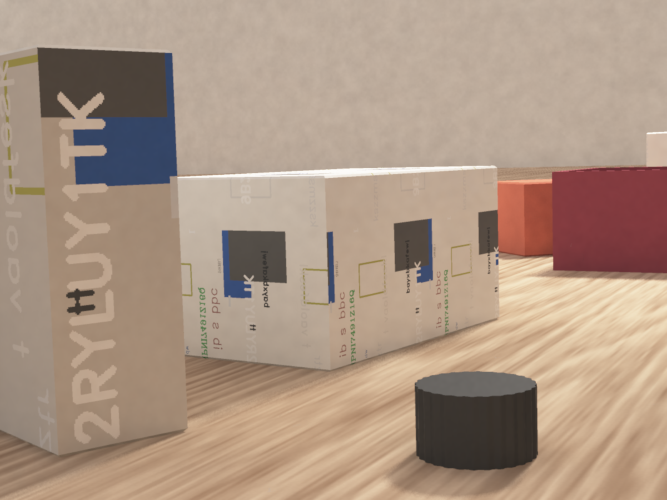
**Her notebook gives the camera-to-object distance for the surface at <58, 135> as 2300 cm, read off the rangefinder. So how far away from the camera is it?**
Roughly 25.6 cm. The 2300 cm figure must have the wrong number or unit.

